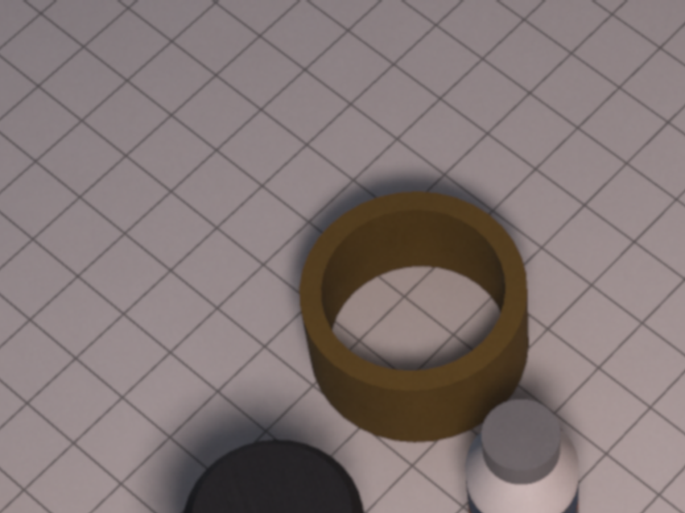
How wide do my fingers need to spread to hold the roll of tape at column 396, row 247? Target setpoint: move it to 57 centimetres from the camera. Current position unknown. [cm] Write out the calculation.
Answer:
Distance from the camera: about 103.7 cm
Endpoints: (303, 320), (527, 313)
Apparent size = sqrt((527 - 303)^2 + (320 - 313)^2) = 224 px
Focal length: about 2540 px
Actual size = distance from the camera * apparent size / focal length = 103.7 * 224 / 2540 = 9.1 cm
